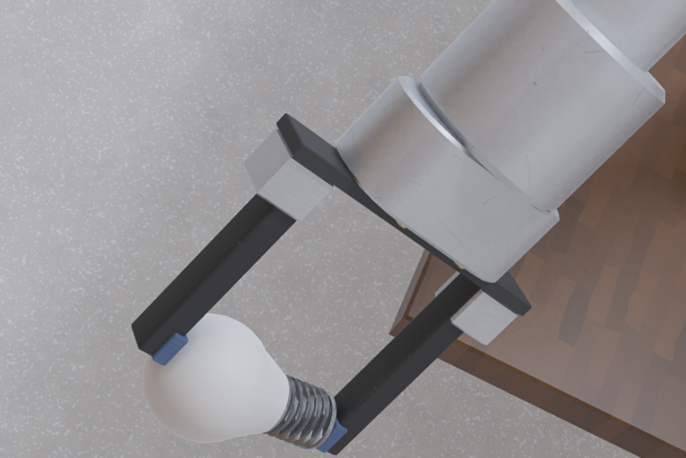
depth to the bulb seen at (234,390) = 58 cm
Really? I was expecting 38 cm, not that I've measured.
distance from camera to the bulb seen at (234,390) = 58 cm
